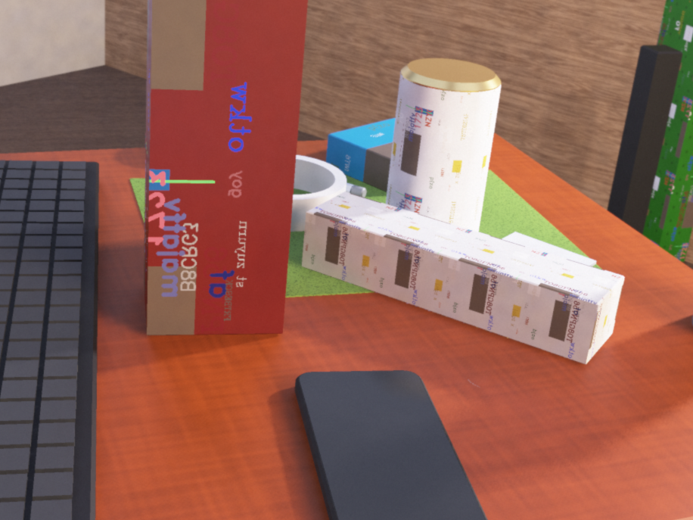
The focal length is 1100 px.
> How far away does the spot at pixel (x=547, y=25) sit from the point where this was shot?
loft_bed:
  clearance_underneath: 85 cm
Estimated at 313.3 cm.
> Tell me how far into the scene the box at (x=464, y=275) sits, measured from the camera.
Close to 65.5 cm.
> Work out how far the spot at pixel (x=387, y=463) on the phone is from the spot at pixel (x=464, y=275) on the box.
About 17.1 cm apart.
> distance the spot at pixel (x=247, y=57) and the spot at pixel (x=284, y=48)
Approximately 1.9 cm.
